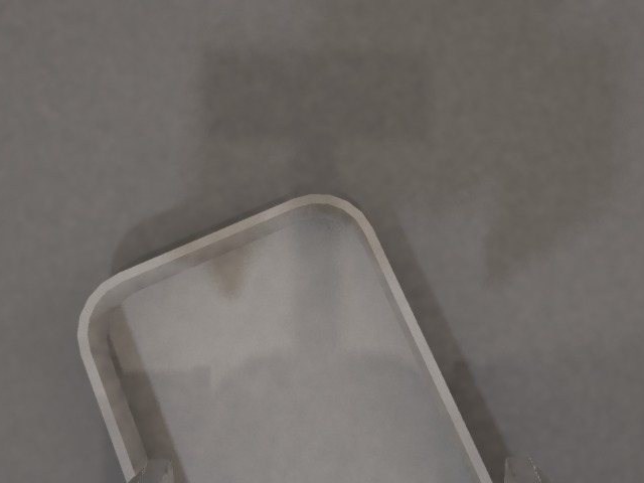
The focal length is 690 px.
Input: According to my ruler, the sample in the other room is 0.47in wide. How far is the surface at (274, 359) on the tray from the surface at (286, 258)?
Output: 1.3in
